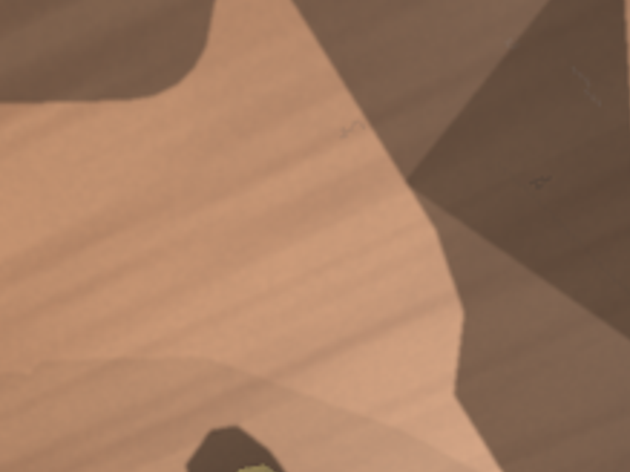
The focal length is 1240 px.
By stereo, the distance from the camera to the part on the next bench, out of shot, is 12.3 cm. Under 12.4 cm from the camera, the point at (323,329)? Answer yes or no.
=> Yes.
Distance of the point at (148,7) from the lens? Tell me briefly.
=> Measured from the camera, the point at (148,7) is 9.4 cm away.
